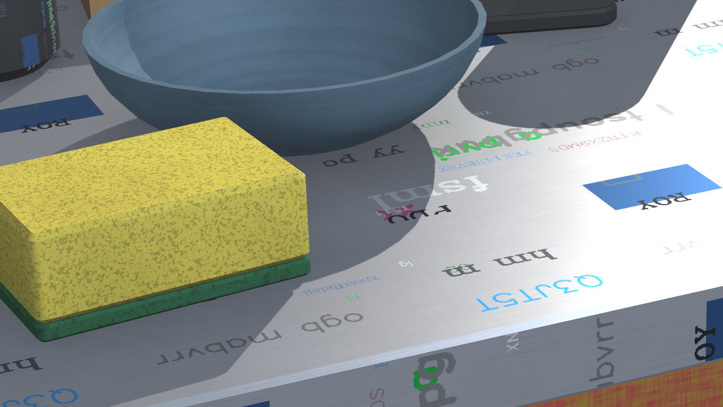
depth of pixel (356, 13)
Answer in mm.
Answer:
~915 mm
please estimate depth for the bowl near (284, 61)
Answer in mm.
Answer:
~910 mm
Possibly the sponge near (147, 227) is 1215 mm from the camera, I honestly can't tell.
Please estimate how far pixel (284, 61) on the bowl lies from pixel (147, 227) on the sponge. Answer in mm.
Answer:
~216 mm
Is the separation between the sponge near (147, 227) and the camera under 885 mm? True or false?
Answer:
true
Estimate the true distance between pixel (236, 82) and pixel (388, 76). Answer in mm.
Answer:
~121 mm
